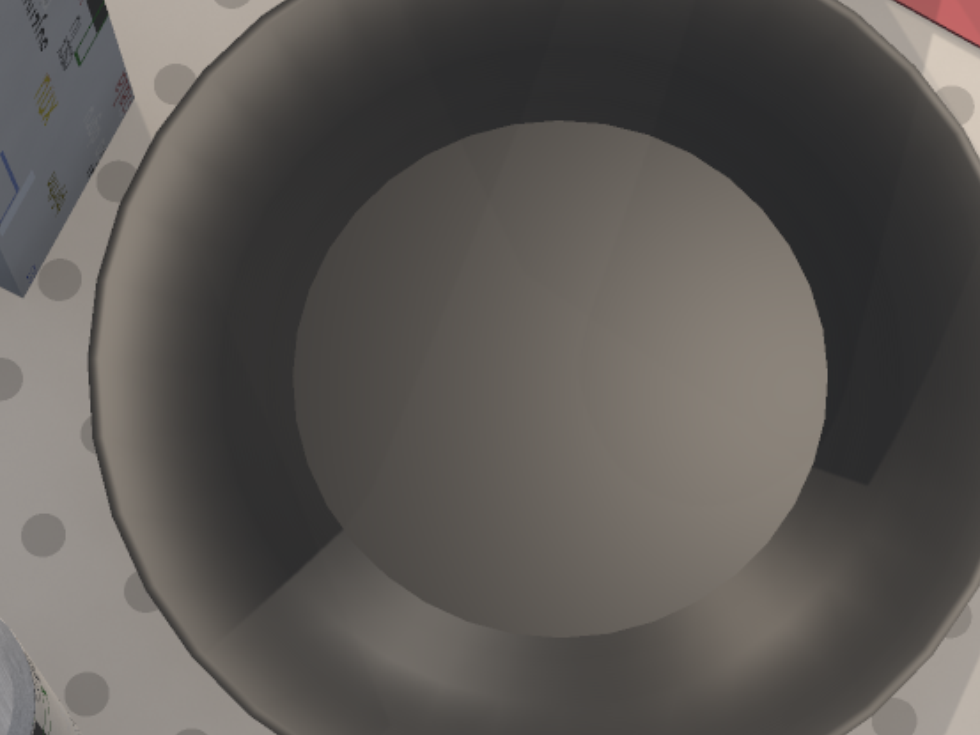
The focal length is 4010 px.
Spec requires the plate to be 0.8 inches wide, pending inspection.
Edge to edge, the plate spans 9.1 inches.
